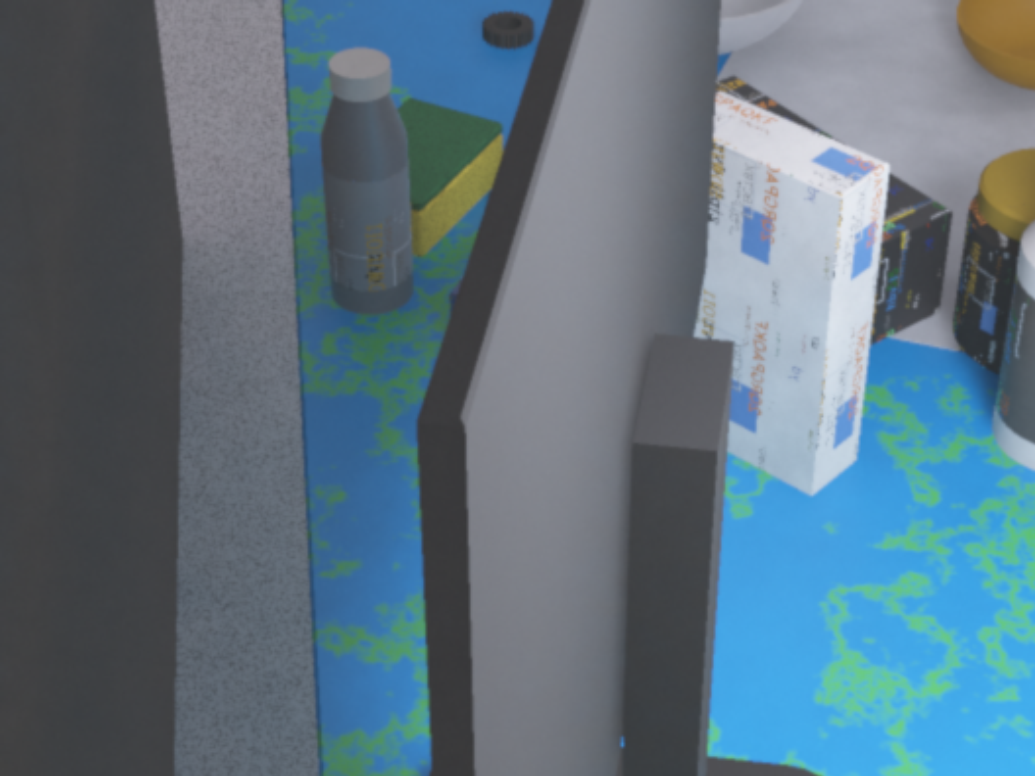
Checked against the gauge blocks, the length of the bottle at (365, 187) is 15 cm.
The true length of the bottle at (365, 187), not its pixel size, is 15 cm.
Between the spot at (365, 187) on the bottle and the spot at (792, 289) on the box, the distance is 25.8 cm.
